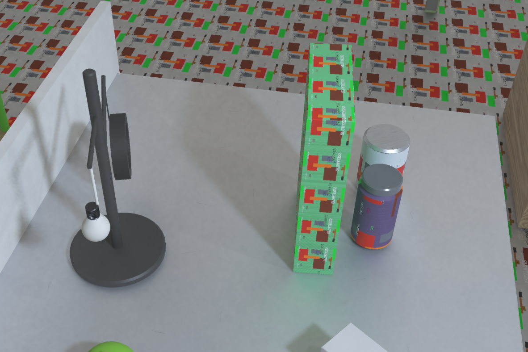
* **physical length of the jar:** 0.136m
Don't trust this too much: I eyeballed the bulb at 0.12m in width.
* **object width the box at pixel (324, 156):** 0.064m
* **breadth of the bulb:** 0.033m
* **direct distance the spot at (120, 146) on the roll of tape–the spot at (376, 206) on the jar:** 0.394m
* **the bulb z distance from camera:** 0.865m
